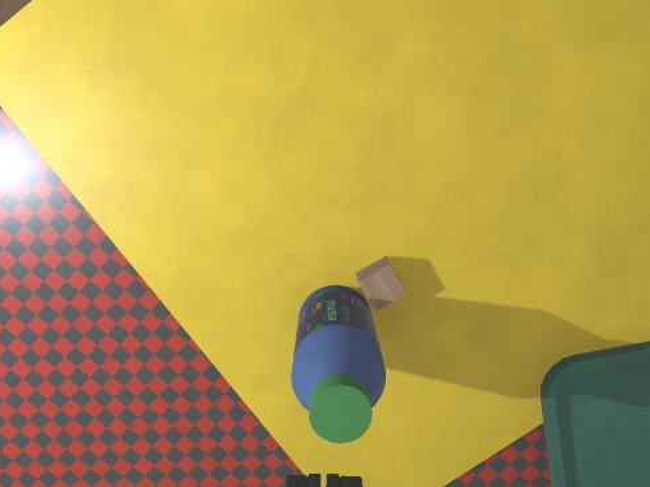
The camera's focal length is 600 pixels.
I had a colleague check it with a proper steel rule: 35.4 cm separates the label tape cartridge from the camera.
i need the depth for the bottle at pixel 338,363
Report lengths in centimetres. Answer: 29.9 cm
